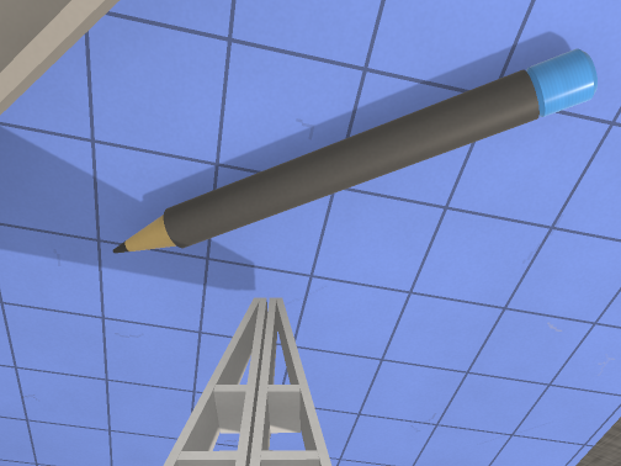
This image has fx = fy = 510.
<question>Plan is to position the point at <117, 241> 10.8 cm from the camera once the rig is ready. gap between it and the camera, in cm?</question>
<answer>12.3</answer>
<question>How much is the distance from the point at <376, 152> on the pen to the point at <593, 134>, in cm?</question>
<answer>4.6</answer>
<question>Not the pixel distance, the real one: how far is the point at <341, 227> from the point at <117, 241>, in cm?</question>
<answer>5.4</answer>
